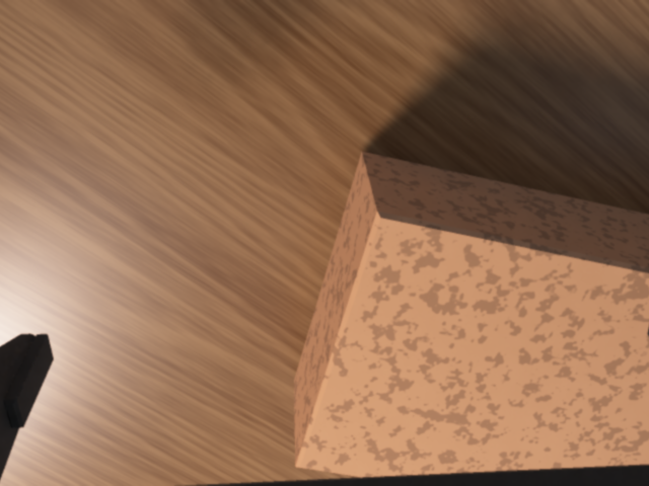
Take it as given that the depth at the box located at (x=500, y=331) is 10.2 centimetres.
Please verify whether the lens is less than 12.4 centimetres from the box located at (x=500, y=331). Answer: yes
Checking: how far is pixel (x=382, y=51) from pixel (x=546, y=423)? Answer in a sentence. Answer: I get 6.1 centimetres.
